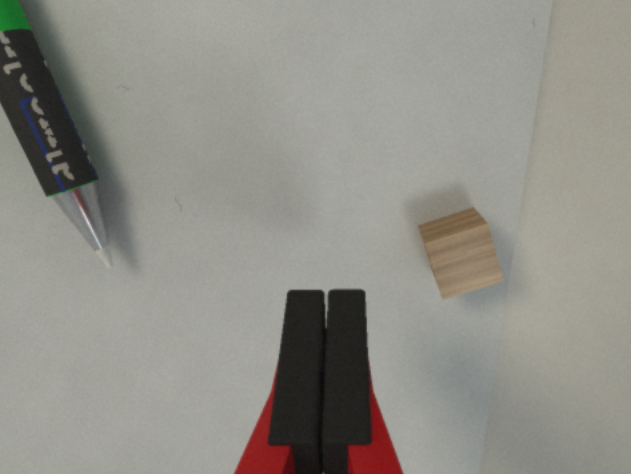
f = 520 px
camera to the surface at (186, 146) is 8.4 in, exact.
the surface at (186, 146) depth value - 8.4 in
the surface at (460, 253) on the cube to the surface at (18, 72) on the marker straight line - 6.8 in
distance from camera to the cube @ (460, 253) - 7.6 in
